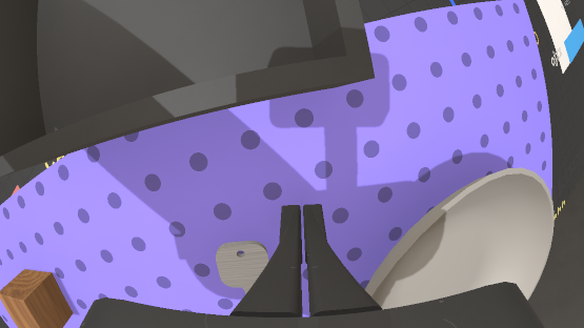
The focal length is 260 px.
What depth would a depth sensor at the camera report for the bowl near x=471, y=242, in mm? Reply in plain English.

The z-distance from the camera to the bowl near x=471, y=242 is 141 millimeters.

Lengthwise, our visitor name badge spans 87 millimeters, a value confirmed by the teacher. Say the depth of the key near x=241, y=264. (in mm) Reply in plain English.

The range from the camera to the key near x=241, y=264 is 122 millimeters.

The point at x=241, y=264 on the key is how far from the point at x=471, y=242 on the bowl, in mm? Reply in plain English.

Straight-line distance, the point at x=471, y=242 on the bowl to the point at x=241, y=264 on the key: 144 millimeters.

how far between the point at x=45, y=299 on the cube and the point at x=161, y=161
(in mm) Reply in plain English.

The point at x=45, y=299 on the cube and the point at x=161, y=161 are 128 millimeters apart.

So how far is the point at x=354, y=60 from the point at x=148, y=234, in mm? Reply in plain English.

The 3D distance between the point at x=354, y=60 and the point at x=148, y=234 comes to 120 millimeters.

